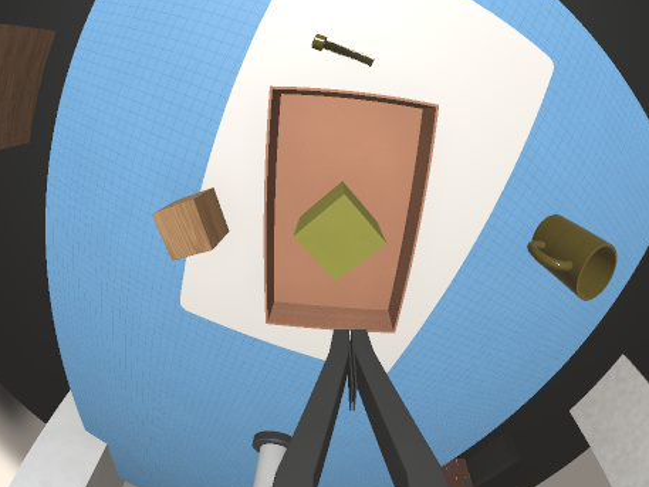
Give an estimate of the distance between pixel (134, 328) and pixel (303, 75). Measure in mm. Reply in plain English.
425 mm
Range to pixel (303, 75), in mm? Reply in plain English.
Approximately 249 mm.
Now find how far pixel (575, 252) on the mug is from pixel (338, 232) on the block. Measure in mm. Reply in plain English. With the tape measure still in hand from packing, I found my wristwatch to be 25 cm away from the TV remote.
They're about 251 mm apart.
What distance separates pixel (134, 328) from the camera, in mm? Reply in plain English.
Depth: 382 mm.
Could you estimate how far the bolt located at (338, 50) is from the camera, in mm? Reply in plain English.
Estimated at 229 mm.
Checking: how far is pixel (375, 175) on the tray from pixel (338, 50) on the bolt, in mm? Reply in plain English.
Estimated: 128 mm.
